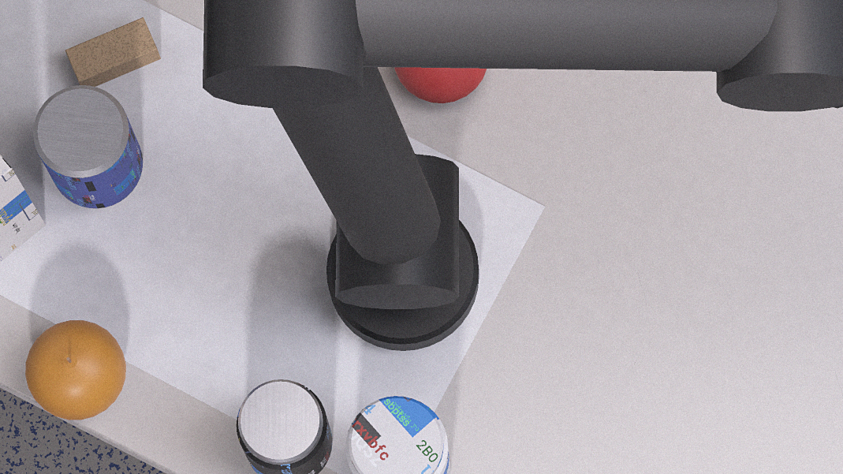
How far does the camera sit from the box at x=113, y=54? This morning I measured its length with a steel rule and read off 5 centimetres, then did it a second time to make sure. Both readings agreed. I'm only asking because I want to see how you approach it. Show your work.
Real span = 5.0 cm (your figure)
Edges: (74, 70), (152, 37)
Span in the image = √((152 − 74)² + (70 − 37)²) = 85 px
Focal length ≈ 3240 px
Distance from the camera = focal length × real span / span in the image = 3240 × 5.0 / 85 = 190.6 cm
